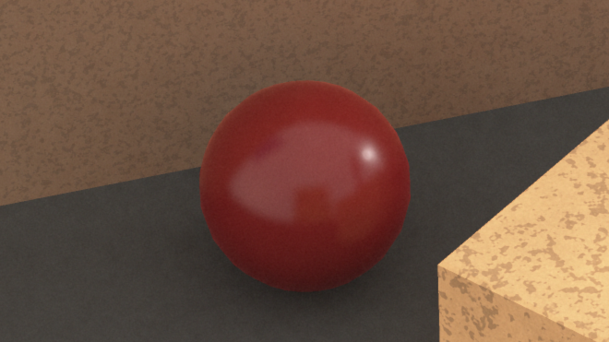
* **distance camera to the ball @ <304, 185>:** 79.8 centimeters
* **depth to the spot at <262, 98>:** 81.1 centimeters
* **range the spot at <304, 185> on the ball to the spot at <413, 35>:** 6.8 centimeters
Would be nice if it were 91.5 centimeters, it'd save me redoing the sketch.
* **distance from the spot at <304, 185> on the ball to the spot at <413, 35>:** 6.8 centimeters
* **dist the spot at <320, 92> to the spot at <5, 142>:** 7.4 centimeters
